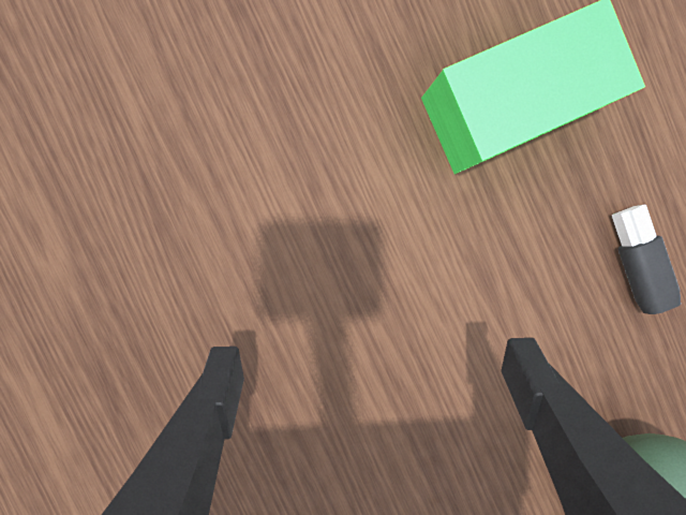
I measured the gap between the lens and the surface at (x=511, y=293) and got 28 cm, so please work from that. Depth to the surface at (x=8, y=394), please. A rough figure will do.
The camera sees the surface at (x=8, y=394) at a depth of 26 cm.

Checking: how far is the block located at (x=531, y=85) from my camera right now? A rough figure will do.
The block located at (x=531, y=85) has a depth from the camera of 23 cm.

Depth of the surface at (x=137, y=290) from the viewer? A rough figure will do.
The z-distance from the camera to the surface at (x=137, y=290) is 26 cm.

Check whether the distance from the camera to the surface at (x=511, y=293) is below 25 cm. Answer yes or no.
No.

